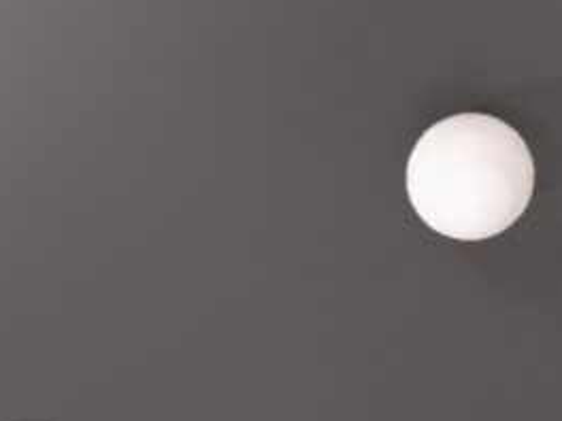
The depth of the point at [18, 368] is 32.4 cm.
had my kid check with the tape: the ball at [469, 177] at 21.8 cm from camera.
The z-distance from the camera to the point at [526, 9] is 23 cm.
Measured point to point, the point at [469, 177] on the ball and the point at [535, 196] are 5.4 cm apart.
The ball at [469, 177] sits 21.8 cm from the camera.
